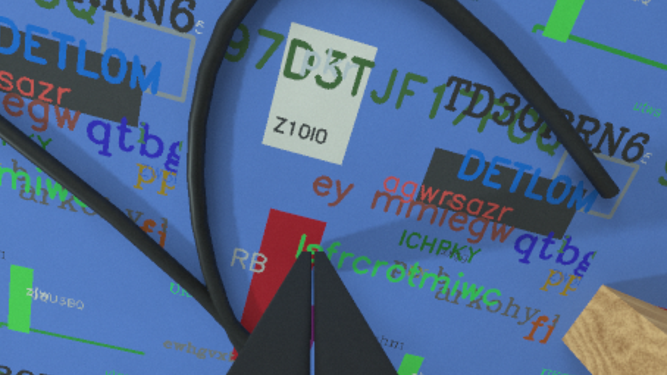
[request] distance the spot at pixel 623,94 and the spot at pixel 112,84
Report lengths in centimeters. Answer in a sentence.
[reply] Measured point to point, the spot at pixel 623,94 and the spot at pixel 112,84 are 18.2 cm apart.
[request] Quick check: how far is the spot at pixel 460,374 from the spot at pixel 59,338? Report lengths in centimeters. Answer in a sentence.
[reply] The direct distance between the spot at pixel 460,374 and the spot at pixel 59,338 works out to 17.9 cm.
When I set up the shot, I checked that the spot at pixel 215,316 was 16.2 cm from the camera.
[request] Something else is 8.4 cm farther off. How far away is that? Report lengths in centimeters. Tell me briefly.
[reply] That comes to 24.6 cm.
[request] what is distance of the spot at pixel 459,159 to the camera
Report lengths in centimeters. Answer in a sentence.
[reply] The spot at pixel 459,159 is at a depth of 15.4 cm.
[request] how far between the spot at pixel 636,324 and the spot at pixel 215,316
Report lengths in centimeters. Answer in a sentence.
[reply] The segment joining the spot at pixel 636,324 and the spot at pixel 215,316 has a length of 16.2 cm.
